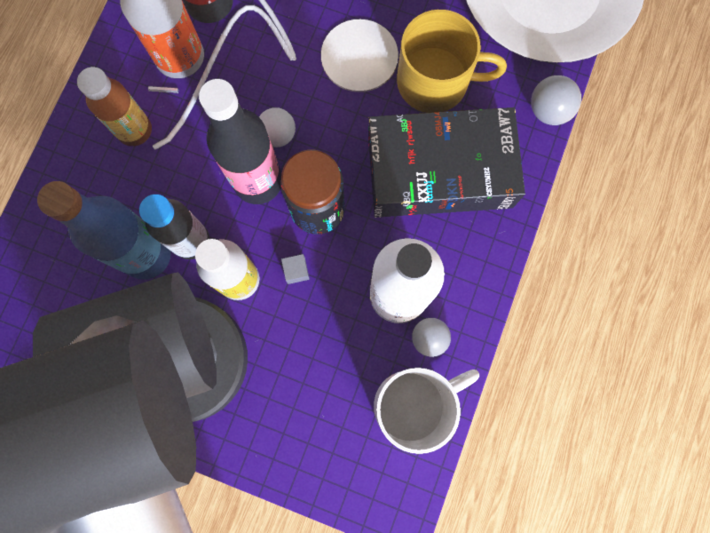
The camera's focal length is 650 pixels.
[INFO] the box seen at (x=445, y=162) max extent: 167mm
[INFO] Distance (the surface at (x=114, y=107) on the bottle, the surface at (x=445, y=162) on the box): 361mm
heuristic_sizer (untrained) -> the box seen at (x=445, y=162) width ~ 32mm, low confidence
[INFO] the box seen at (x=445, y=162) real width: 112mm
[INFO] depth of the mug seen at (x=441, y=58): 801mm
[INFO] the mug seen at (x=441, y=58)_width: 106mm
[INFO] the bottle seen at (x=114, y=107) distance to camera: 692mm
